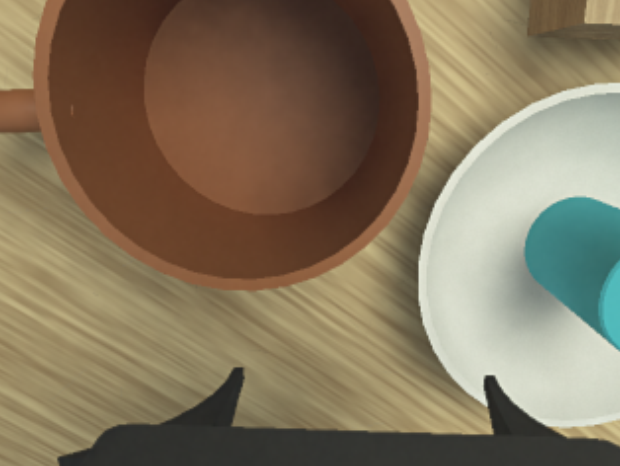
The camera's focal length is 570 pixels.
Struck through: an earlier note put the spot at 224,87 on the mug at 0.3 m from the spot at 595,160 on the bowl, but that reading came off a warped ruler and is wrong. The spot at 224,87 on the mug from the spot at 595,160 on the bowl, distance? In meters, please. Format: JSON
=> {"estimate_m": 0.136}
